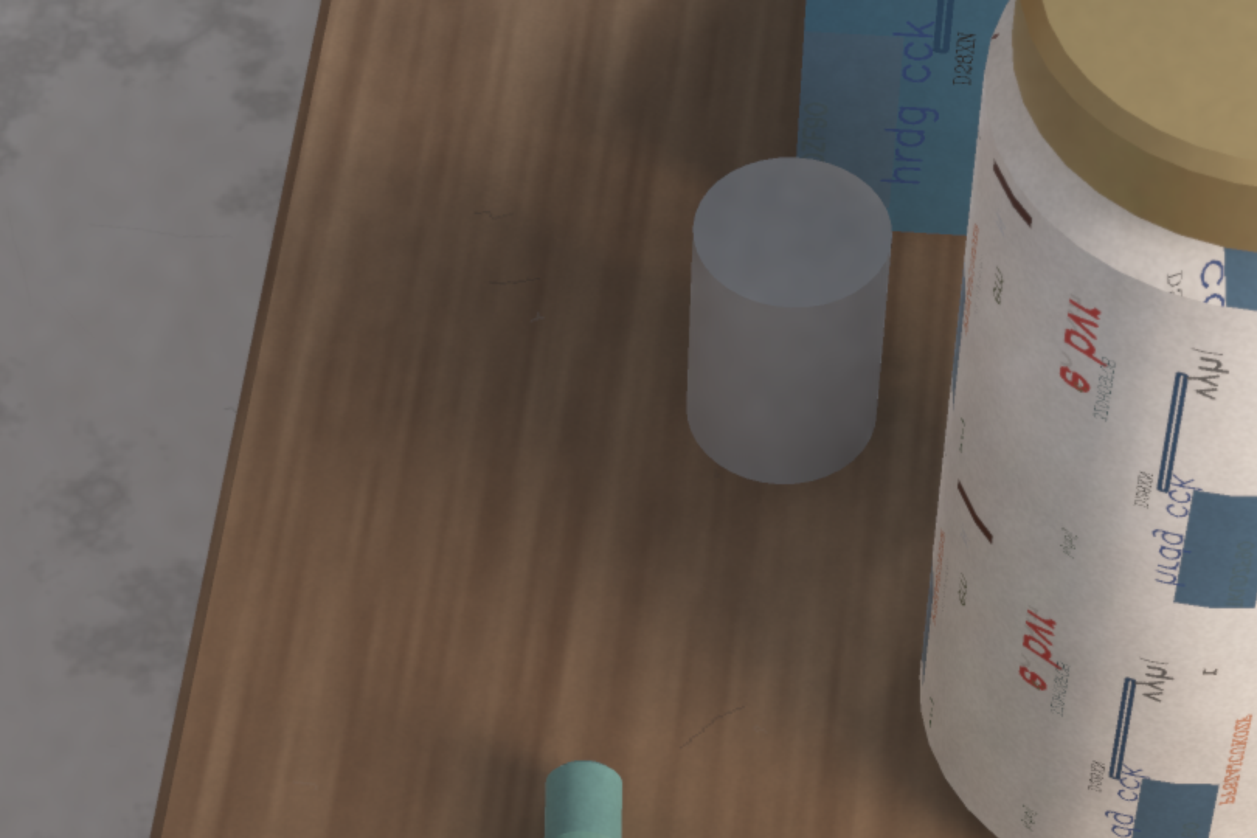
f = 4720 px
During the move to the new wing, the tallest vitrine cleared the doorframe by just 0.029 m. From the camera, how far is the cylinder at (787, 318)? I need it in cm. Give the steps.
True span ≈ 2.8 cm
Opposite edges: (689, 317), (883, 324)
Span in the image = √((883 − 689)² + (324 − 317)²) = 194 px
Depth = focal length × true span / span in the image = 4720 × 2.8 / 194 = 68.1 cm
